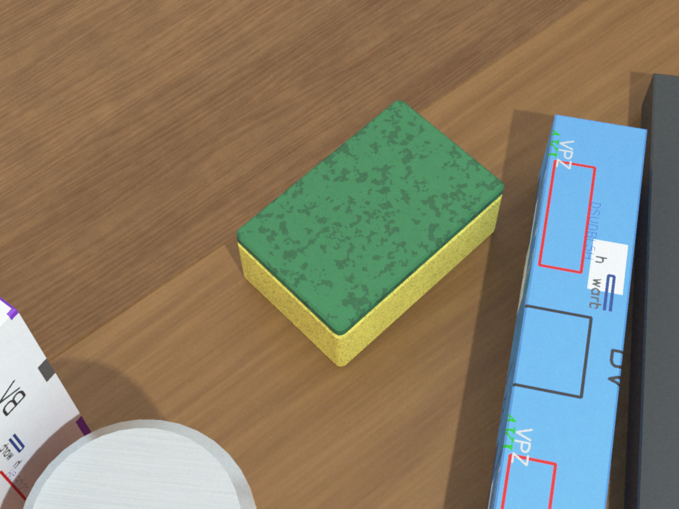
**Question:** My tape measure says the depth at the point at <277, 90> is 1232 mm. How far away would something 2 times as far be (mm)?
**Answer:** 2464

